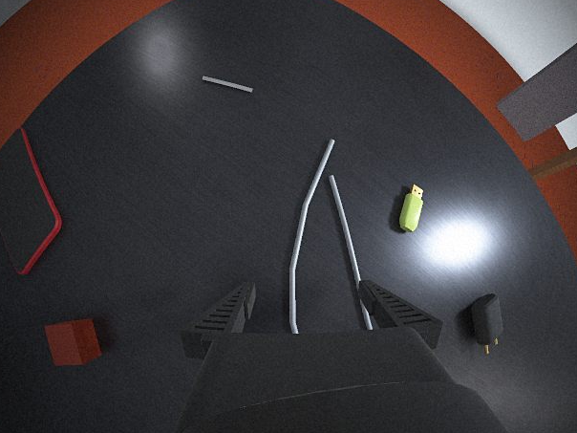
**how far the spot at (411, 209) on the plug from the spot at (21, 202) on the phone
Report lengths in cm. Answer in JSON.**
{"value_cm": 35.3}

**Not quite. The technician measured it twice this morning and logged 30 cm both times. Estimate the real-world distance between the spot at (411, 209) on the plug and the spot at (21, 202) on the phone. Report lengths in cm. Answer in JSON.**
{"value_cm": 30}

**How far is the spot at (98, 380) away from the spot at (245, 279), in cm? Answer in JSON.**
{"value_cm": 12.9}

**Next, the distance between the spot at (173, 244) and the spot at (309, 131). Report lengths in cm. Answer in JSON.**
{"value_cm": 12.3}

